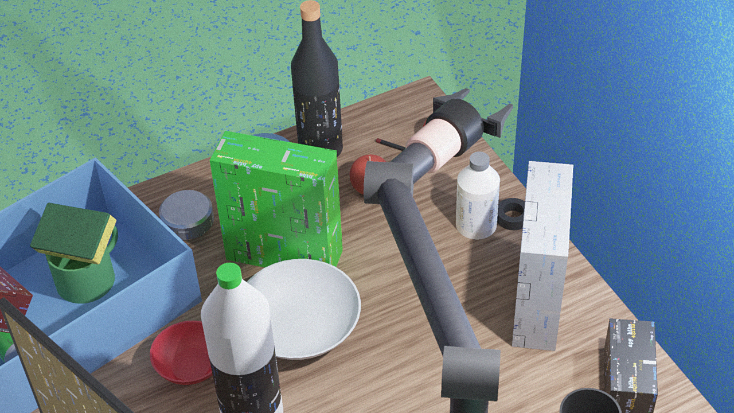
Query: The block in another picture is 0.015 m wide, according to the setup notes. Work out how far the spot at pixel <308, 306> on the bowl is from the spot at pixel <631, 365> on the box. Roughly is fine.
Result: 0.5 m
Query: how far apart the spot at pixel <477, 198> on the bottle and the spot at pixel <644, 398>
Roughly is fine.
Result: 0.4 m
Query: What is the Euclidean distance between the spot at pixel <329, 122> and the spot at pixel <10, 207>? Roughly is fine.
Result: 0.5 m
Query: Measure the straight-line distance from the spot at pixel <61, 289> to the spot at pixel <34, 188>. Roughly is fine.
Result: 1.2 m
